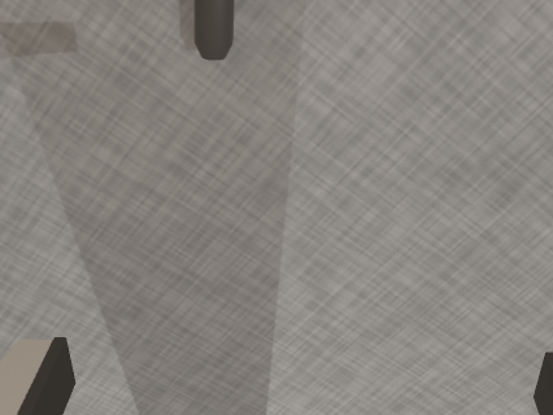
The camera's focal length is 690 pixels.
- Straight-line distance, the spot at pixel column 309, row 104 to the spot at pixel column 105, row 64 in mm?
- roughly 102mm
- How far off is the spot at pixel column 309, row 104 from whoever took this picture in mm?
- roughly 352mm
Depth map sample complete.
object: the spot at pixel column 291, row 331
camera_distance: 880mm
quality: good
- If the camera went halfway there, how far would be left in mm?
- 440mm
